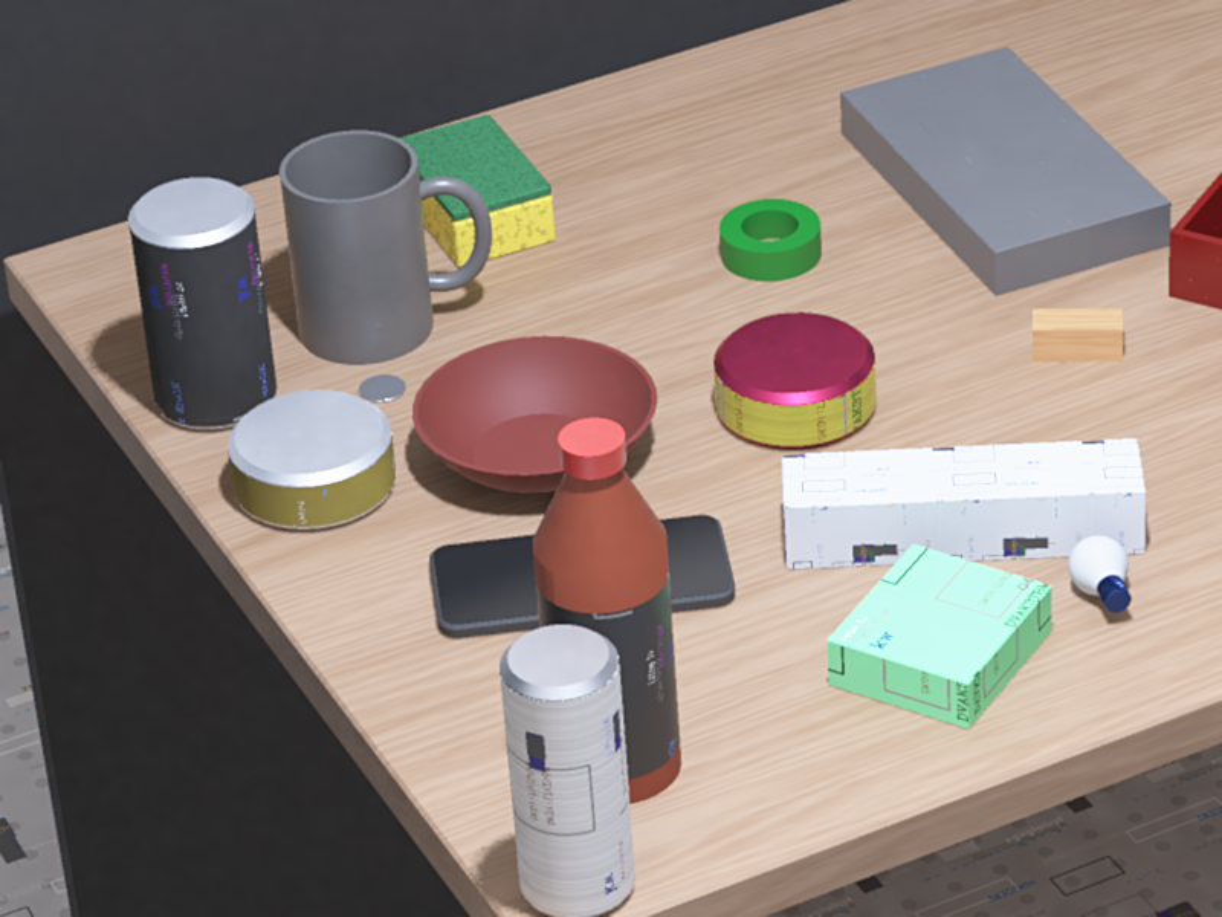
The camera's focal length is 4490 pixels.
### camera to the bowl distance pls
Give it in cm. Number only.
237

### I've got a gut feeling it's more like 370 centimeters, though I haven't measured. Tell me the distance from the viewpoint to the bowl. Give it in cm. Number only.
237

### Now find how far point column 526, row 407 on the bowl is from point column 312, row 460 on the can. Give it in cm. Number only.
14

